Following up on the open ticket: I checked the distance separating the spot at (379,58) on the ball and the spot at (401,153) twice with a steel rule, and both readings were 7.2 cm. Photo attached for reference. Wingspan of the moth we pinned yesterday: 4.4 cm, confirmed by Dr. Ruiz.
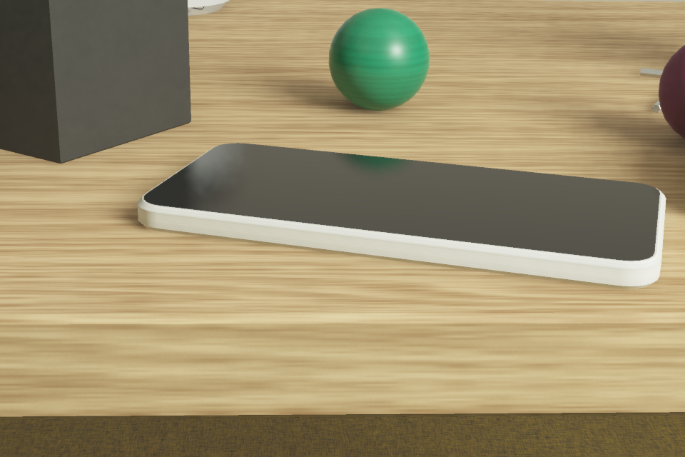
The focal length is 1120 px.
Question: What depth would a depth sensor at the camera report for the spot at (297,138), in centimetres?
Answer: 59 cm.

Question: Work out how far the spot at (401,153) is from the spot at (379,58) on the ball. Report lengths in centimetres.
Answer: 7.2 cm.

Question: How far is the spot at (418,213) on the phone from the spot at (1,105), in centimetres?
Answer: 22.9 cm.

